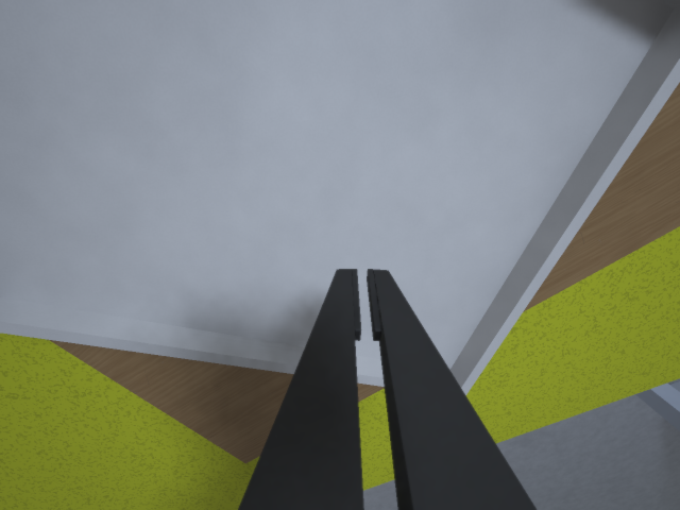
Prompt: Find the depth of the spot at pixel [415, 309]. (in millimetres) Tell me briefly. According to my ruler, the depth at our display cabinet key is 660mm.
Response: The z-distance from the camera to the spot at pixel [415, 309] is 196mm.

